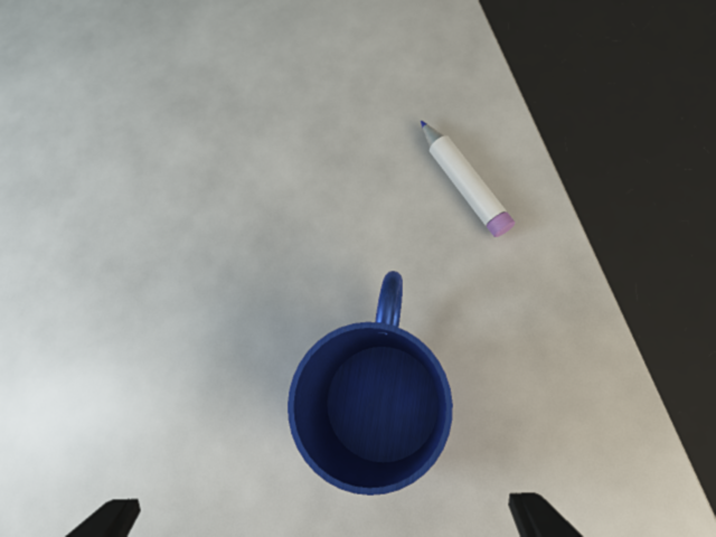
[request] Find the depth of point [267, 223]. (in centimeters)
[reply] ~34.5 cm
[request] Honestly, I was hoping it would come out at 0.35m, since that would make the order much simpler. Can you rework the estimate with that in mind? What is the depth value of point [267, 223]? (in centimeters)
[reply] ~34.5 cm
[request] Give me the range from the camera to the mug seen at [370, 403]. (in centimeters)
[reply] ~29.6 cm
